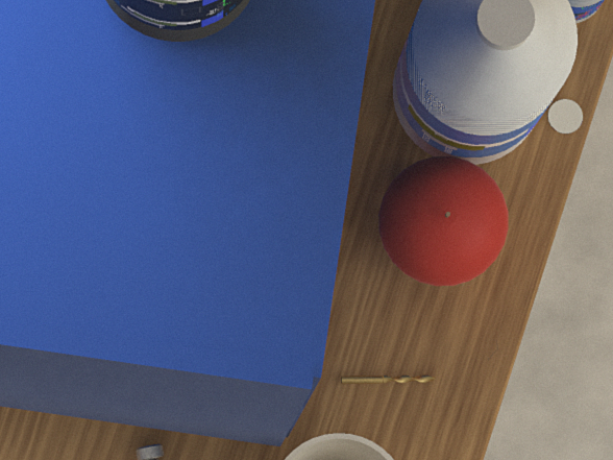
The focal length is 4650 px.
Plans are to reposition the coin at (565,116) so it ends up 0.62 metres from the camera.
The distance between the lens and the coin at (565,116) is 2.71 metres.
